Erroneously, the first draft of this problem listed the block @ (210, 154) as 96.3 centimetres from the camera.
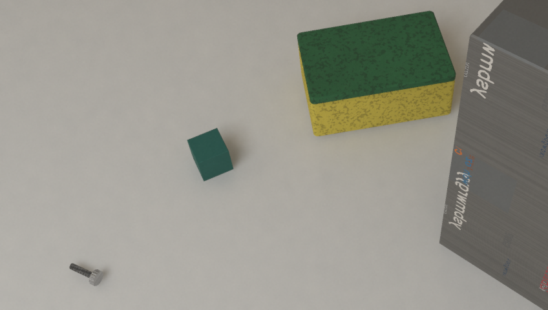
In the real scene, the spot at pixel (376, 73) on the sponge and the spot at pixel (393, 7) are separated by 11 centimetres, point to point.
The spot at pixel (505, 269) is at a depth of 41.4 centimetres.
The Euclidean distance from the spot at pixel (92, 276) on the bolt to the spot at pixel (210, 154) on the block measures 10.3 centimetres.
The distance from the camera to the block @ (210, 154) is 47.6 centimetres.
